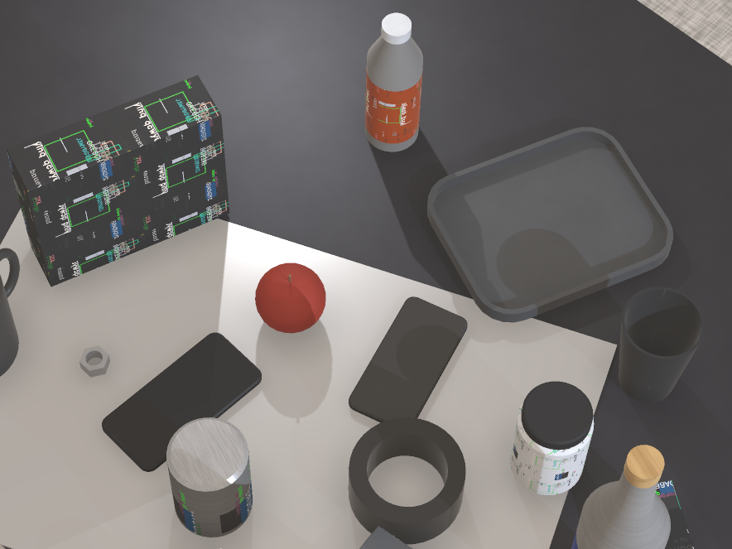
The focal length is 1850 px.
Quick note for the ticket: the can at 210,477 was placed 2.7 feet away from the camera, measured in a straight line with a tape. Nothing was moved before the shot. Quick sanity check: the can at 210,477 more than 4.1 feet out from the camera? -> no
